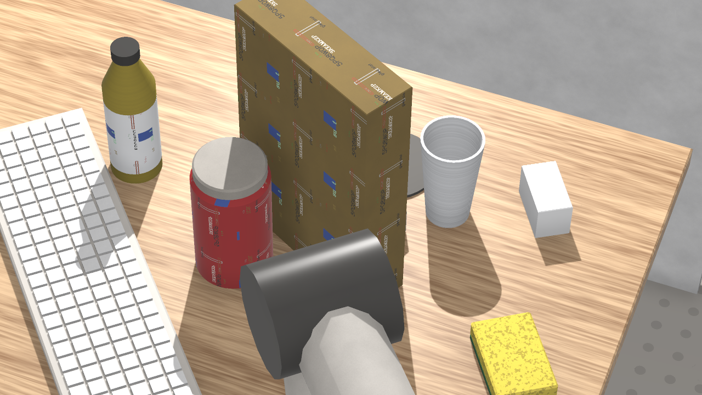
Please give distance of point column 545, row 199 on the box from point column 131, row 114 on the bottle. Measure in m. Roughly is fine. 0.4 metres
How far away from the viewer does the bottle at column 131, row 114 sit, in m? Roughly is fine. 2.1 metres
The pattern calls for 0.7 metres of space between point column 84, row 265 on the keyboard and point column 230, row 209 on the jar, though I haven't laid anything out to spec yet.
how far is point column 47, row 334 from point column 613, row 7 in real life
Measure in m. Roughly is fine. 1 metre
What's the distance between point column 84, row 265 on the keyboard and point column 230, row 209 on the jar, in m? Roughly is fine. 0.2 metres
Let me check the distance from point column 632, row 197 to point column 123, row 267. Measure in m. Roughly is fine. 0.6 metres
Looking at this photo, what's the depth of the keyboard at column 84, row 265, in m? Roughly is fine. 2 metres
